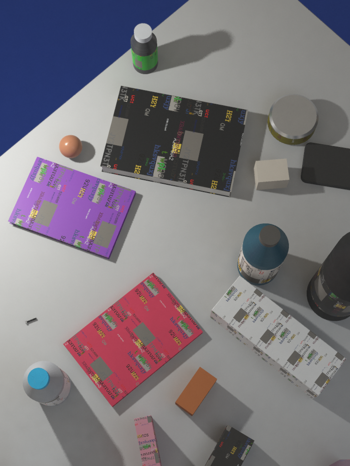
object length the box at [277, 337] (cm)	21
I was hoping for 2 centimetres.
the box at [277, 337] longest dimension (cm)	21
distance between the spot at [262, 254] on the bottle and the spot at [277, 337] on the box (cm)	14
